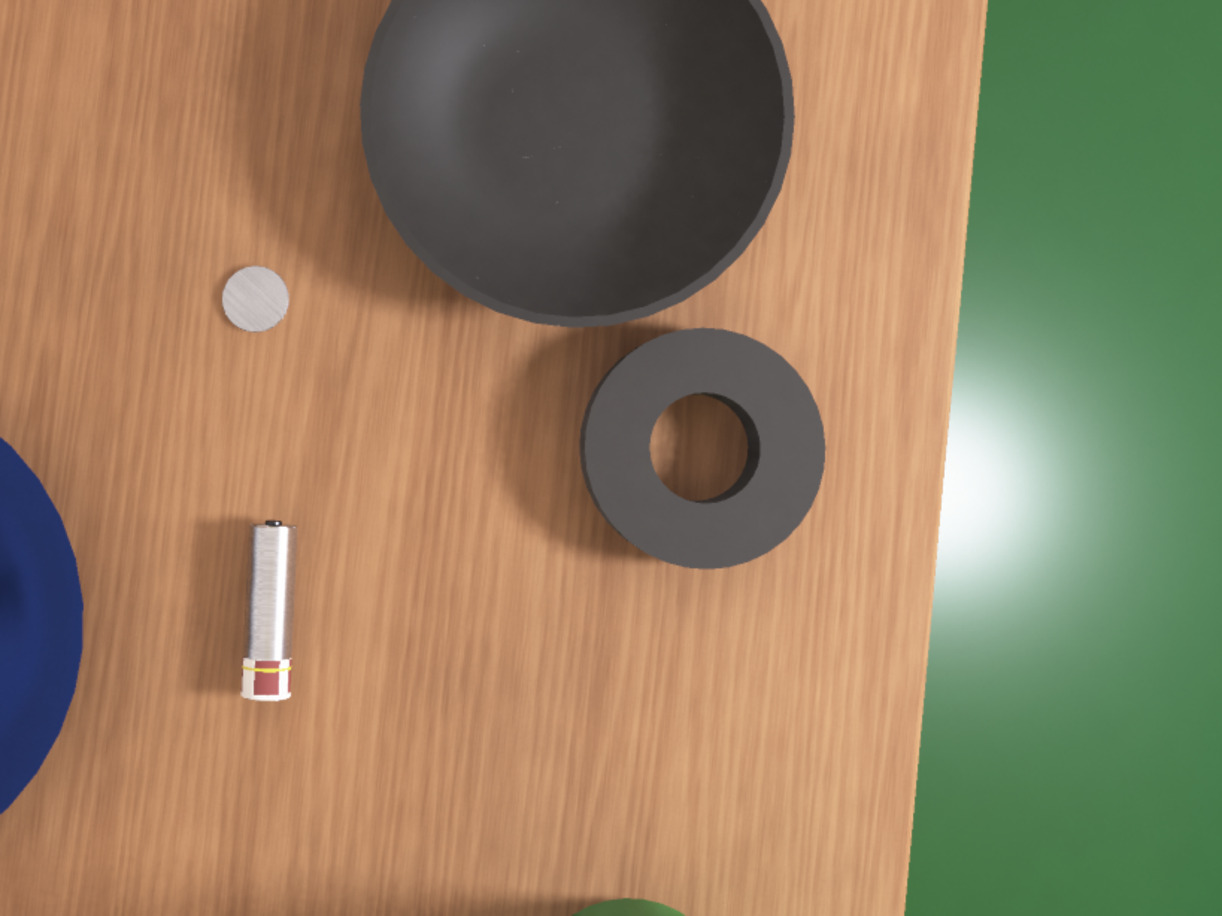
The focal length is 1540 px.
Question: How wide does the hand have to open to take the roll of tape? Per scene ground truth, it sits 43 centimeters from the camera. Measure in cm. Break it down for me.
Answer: Distance from the camera ≈ 43.0 cm (your figure)
Opposite edges: (579, 449), (824, 449)
Span in pixels = 824 - 579 = 245 px
Physical span = distance from the camera * span in pixels / focal length = 43.0 * 245 / 1540 = 6.8 cm
